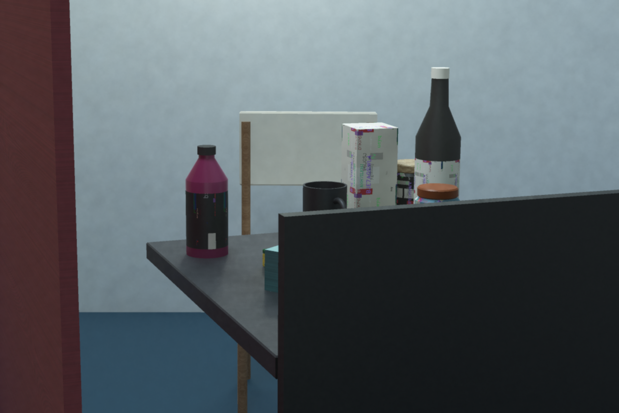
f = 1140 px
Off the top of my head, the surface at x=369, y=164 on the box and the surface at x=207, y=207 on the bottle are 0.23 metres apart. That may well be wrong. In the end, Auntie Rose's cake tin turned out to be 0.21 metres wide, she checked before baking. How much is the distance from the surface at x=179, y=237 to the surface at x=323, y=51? 0.88 metres
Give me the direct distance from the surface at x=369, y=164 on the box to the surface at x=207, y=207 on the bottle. Roughly 0.3 metres in a straight line.
